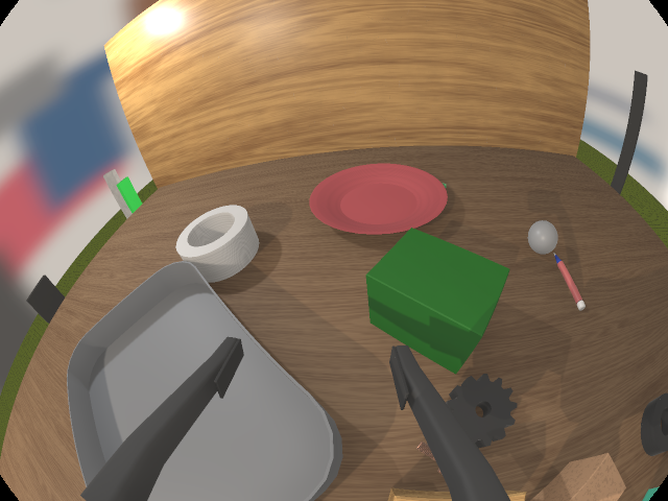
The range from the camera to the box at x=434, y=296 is 0.16 m.
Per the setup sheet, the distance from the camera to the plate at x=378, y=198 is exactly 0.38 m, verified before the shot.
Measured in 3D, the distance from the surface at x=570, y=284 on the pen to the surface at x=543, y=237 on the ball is 0.07 m.
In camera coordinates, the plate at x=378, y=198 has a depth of 0.38 m.
